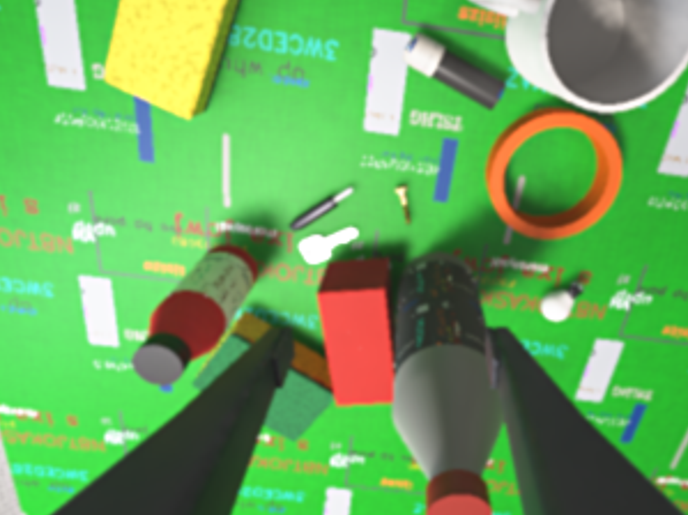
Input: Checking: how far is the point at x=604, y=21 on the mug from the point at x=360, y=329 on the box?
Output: 27.5 centimeters
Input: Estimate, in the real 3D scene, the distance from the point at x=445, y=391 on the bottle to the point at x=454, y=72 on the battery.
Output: 20 centimeters
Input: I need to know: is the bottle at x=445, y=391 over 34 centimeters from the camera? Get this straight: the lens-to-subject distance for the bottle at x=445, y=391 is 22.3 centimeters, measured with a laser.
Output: no
